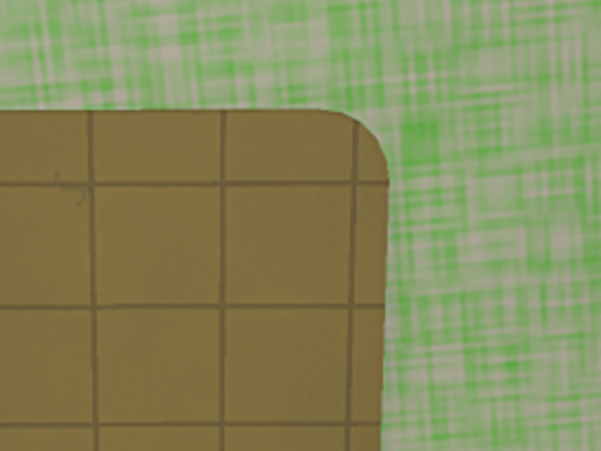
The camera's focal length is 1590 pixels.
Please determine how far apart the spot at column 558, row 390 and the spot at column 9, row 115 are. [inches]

3.7 inches.

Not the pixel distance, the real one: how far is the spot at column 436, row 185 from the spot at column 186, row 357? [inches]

1.8 inches.

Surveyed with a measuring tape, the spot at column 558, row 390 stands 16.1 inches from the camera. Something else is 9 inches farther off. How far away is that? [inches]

25.1 inches.

